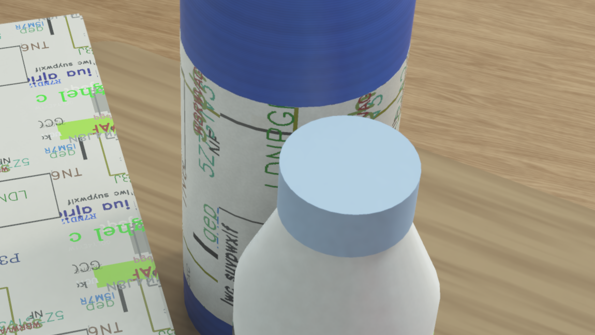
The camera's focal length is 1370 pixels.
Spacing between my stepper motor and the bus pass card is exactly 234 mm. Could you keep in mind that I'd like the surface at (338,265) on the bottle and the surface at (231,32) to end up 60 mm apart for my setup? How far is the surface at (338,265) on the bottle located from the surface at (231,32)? ~69 mm
